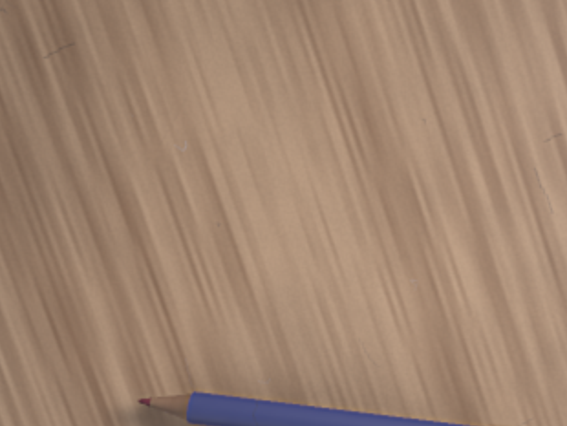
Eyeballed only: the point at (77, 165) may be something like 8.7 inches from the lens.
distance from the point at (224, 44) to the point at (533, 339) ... 4.7 inches
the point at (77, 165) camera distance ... 6.8 inches
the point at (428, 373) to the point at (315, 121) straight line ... 3.1 inches
